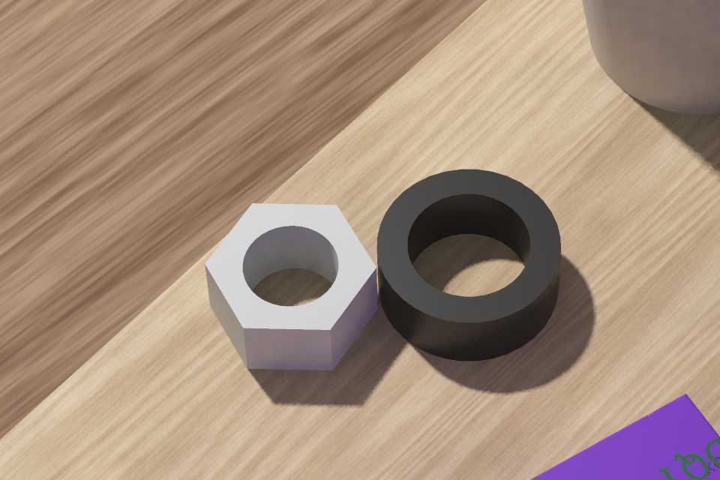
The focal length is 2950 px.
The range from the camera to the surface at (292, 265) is 30.9 inches.
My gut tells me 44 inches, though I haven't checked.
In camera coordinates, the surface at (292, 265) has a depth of 30.9 inches.
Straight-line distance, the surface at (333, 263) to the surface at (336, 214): 0.5 inches.
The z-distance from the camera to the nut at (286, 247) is 30.6 inches.
